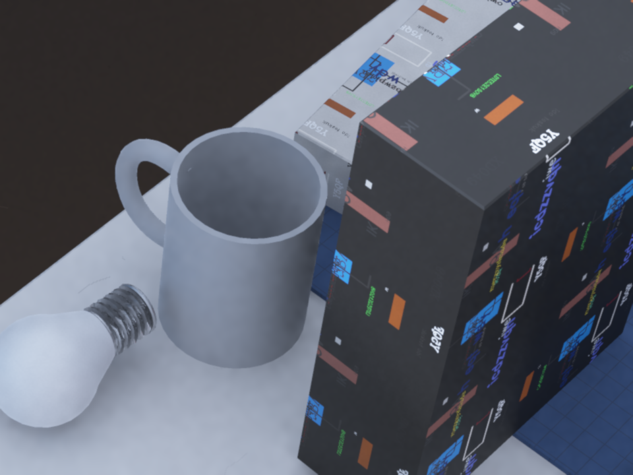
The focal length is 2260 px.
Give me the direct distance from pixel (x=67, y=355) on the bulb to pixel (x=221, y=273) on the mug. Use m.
approx. 0.076 m

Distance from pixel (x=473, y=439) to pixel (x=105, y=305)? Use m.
approx. 0.173 m

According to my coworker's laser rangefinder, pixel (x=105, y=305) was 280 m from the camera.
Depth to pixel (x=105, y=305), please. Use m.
About 1.001 m, going by the photo. Is 280 m a typo?

